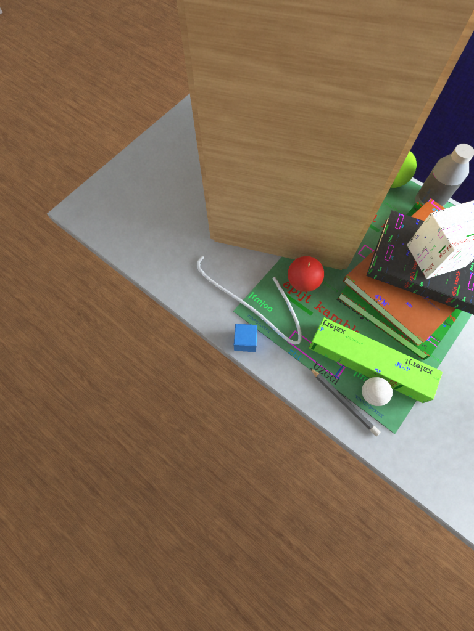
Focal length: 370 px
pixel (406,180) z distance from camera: 68.6 cm.
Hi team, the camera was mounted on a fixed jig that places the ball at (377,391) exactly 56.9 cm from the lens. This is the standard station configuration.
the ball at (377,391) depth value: 56.9 cm.
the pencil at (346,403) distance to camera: 59.6 cm.
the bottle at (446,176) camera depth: 66 cm.
